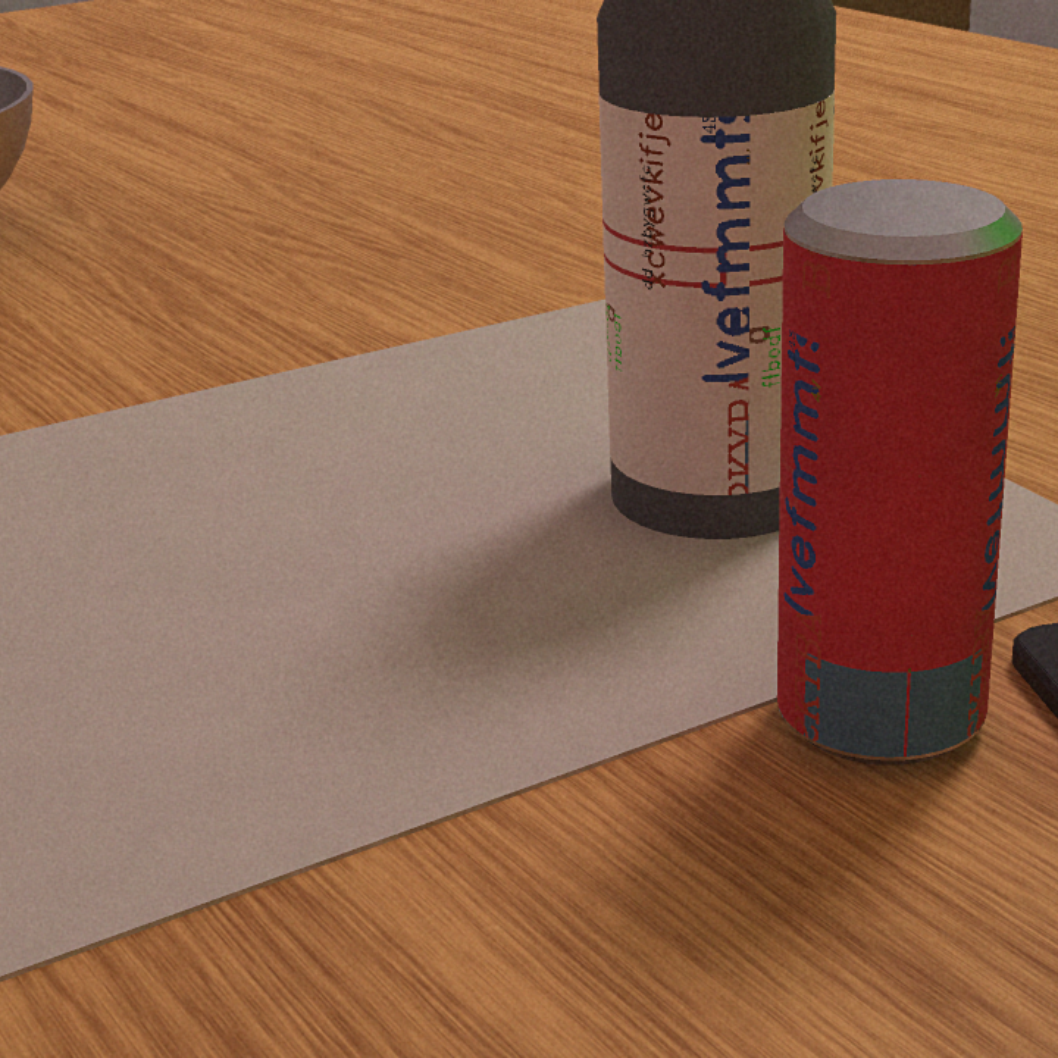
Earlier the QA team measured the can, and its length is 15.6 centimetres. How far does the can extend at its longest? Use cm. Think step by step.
Actual size ~ 15.6 cm (your figure)
There's nothing to calculate: the length is 15.6 cm.
